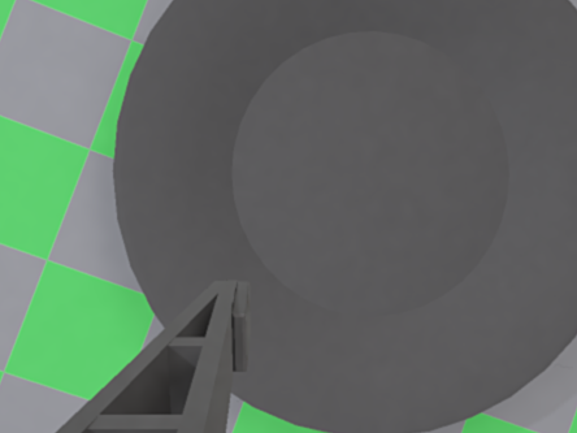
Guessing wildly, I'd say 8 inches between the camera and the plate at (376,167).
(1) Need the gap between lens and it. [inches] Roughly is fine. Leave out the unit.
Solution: 10
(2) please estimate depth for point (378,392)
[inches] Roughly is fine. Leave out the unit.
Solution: 9
